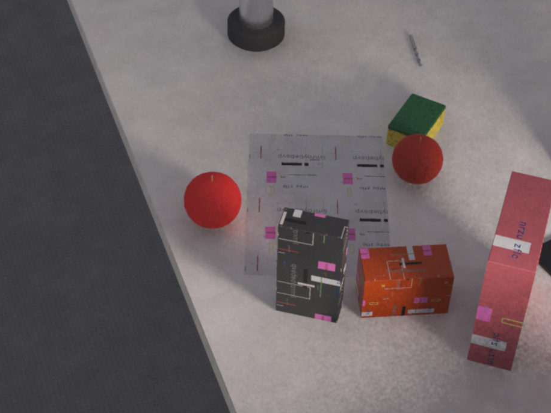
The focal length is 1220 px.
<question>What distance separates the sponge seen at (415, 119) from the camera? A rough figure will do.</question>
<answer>1.9m</answer>
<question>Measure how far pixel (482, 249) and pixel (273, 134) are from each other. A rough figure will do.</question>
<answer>0.4m</answer>
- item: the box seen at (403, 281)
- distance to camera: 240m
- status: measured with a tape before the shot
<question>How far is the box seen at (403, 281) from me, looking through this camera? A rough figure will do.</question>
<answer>I think there's been a mix-up: it looks like 1.6m, not 240m.</answer>
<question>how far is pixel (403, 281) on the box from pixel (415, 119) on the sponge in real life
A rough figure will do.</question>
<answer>0.4m</answer>
